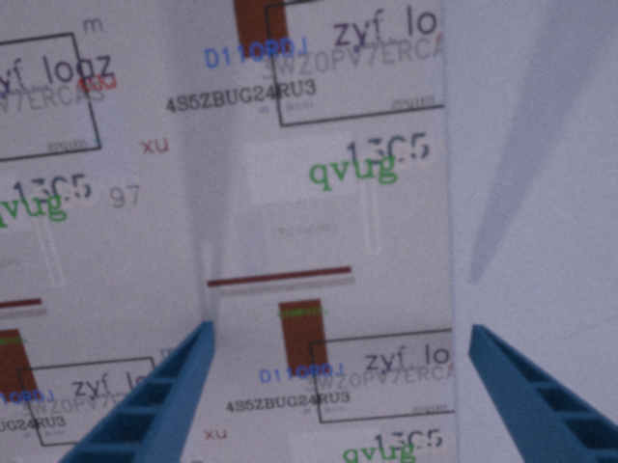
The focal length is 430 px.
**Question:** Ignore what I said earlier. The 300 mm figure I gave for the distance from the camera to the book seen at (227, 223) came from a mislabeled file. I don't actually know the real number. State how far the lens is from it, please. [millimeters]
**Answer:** 113 mm.

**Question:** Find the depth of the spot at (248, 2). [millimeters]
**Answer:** 99 mm.

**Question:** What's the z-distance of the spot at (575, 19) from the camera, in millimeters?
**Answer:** 112 mm.

